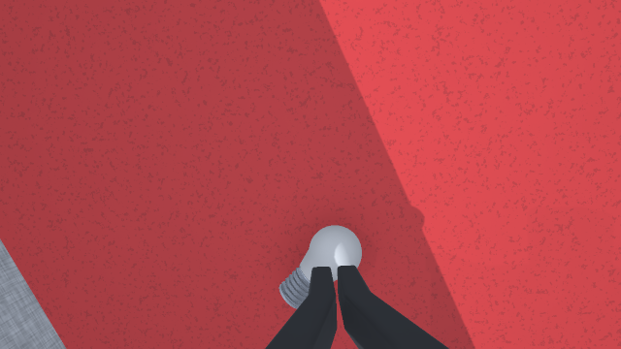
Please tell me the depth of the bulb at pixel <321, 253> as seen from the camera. Approximately 0.25 m
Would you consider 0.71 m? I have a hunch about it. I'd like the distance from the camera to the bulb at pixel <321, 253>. Approximately 0.25 m
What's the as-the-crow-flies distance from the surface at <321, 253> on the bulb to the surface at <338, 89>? Approximately 0.13 m
